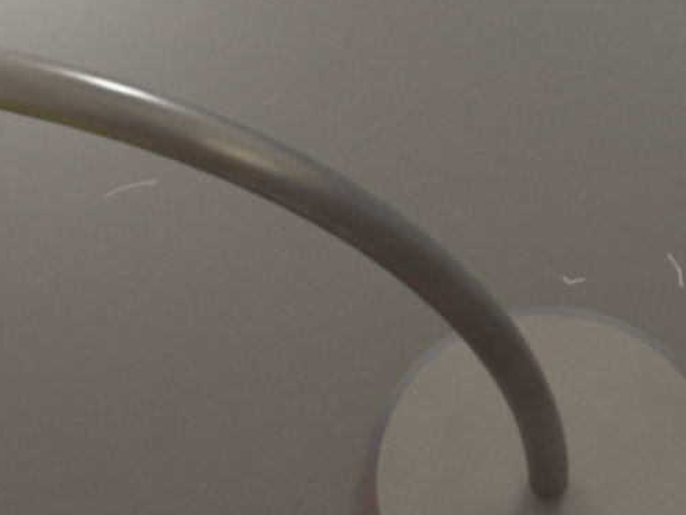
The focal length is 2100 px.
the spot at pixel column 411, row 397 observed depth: 76 cm
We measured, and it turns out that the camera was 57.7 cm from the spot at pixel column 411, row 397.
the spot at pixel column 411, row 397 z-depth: 57.7 cm
